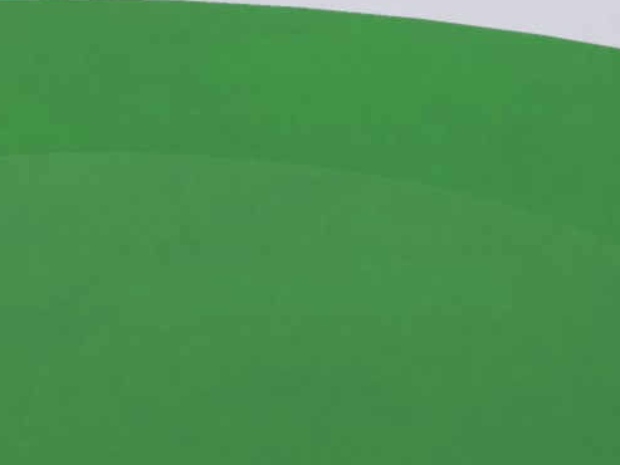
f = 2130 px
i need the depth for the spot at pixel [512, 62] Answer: 34.5 centimeters
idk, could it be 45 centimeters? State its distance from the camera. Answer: 34.5 centimeters
